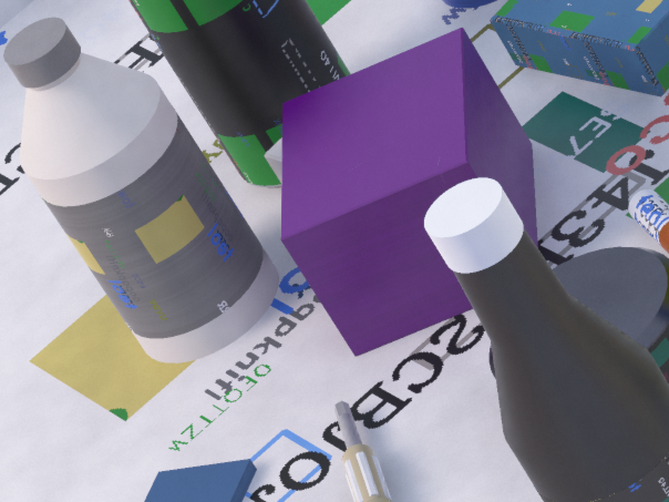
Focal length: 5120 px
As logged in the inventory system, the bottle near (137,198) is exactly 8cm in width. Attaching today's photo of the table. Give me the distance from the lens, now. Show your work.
True size ≈ 8.0 cm (your figure)
Edges: (62, 228), (194, 141)
Apparent size = √((194 - 62)² + (228 - 141)²) = 158 px
Depth = focal length × true size / apparent size = 5120 × 8.0 / 158 = 259.2 cm
